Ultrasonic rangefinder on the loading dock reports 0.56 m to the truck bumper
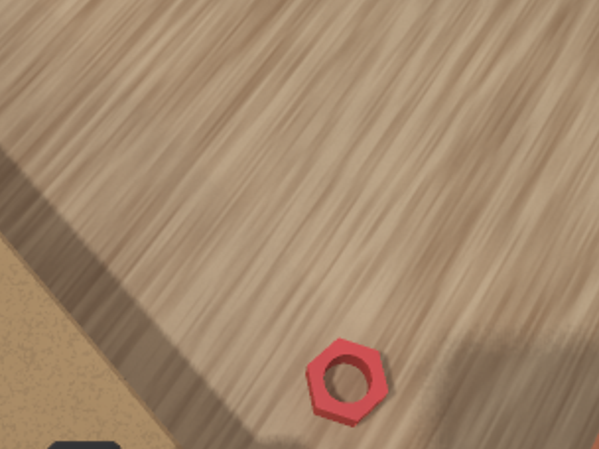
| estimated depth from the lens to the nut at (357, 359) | 0.195 m. |
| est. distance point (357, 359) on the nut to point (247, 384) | 0.025 m. |
